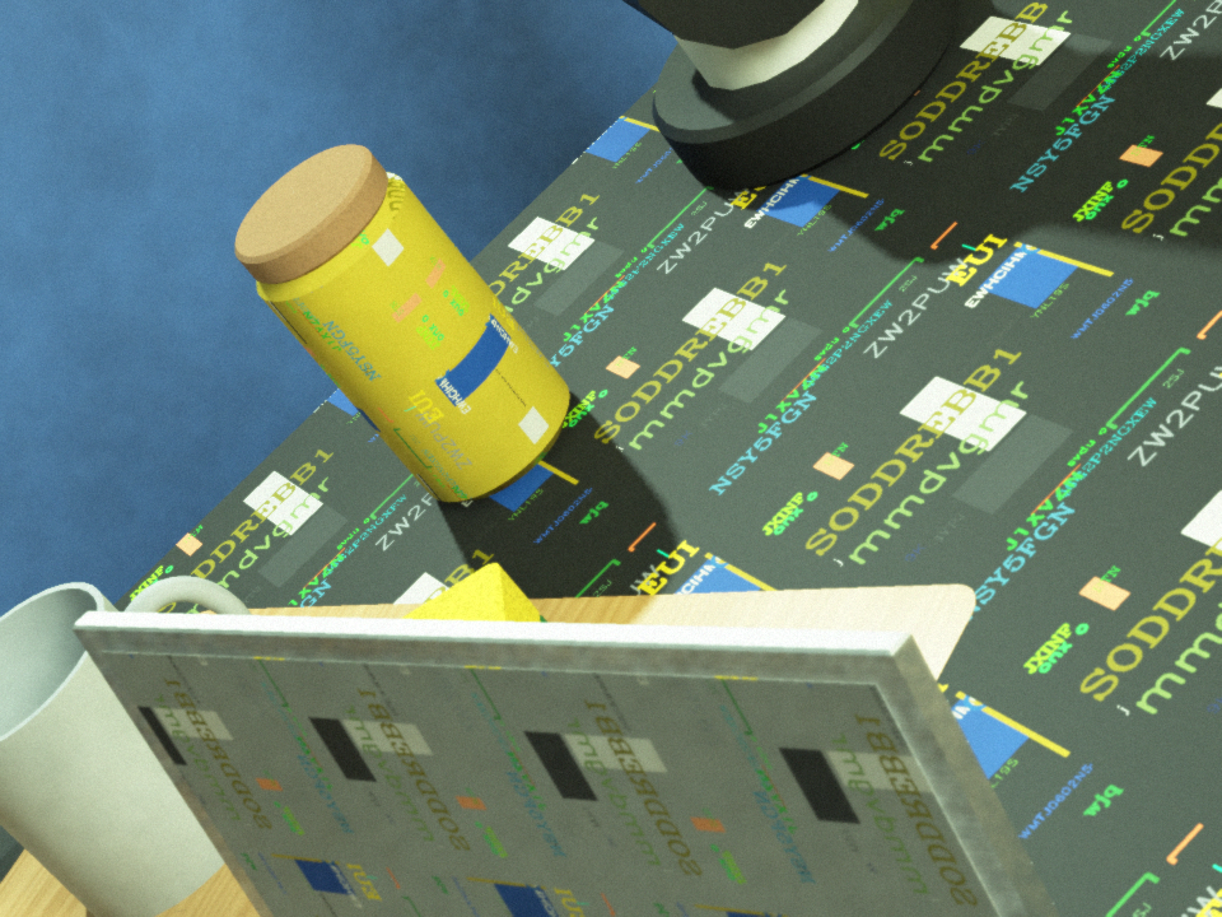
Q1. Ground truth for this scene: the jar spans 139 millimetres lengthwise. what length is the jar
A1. 139 millimetres.

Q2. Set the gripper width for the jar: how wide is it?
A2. 65 millimetres.

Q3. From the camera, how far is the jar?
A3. 1113 millimetres.

